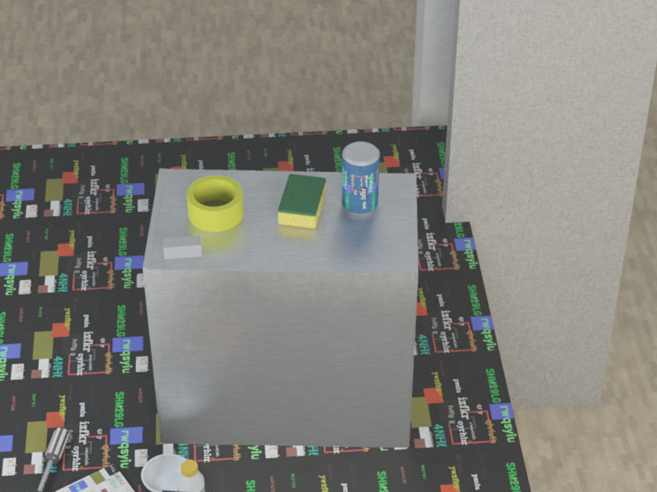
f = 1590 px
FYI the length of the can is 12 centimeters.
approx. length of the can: 12 centimeters.
